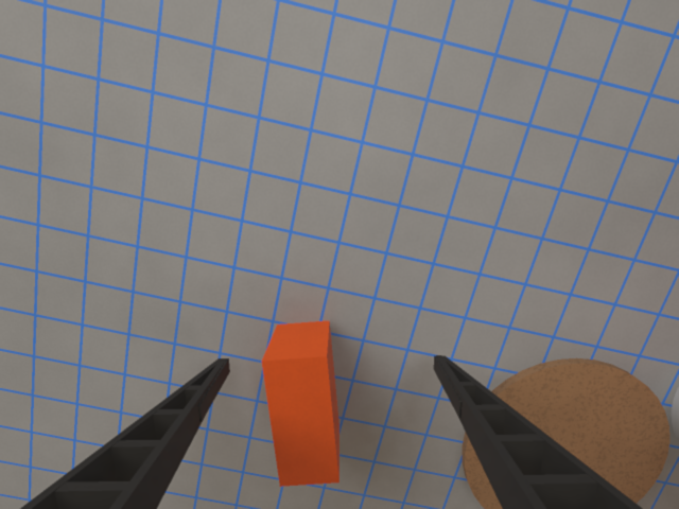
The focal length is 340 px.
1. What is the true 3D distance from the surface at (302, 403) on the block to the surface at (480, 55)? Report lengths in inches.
5.4 inches.
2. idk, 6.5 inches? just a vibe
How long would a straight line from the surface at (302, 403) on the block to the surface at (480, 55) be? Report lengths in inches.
5.4 inches.
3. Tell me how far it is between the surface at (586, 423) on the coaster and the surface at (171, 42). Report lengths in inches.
8.9 inches.
